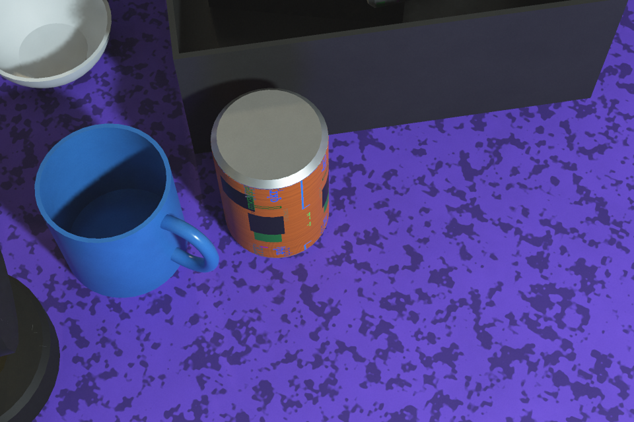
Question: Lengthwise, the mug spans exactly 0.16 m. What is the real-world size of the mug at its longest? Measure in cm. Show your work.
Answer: Real span ≈ 16.0 cm (from the question)
There's nothing to calculate: the length is 16.0 cm.
